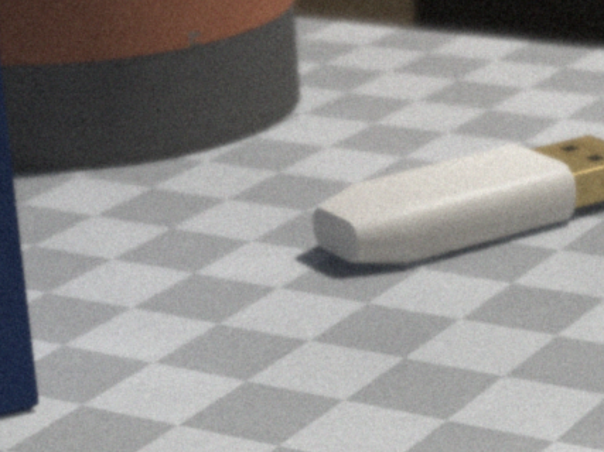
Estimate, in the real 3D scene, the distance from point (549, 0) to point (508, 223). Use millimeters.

Roughly 2164 millimeters.

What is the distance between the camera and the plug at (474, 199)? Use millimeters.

Roughly 265 millimeters.

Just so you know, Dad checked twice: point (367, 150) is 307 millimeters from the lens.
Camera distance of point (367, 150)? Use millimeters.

307 millimeters.

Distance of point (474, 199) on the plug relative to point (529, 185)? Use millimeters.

Roughly 8 millimeters.

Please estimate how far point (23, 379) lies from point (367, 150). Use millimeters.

Roughly 89 millimeters.

